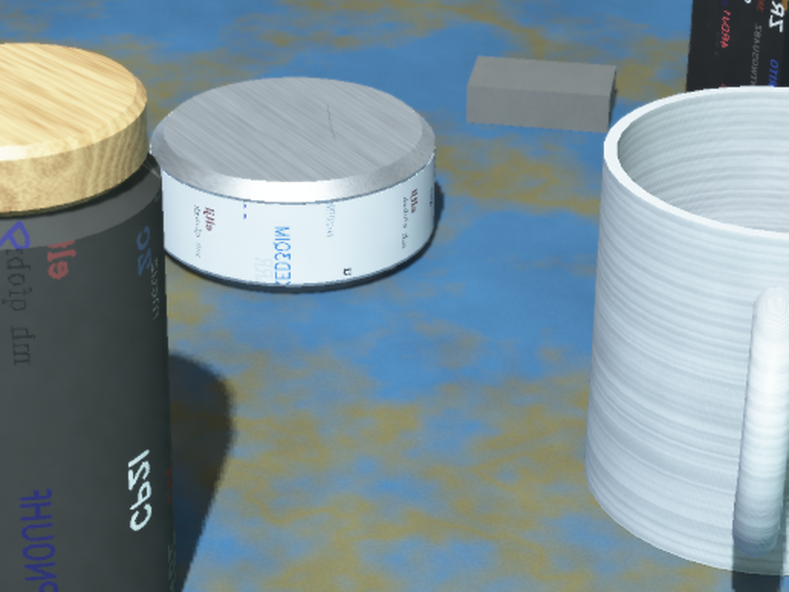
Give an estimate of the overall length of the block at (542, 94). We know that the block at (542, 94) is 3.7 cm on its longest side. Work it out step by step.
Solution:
True size ≈ 3.7 cm, as given
So the length is 3.7 cm.
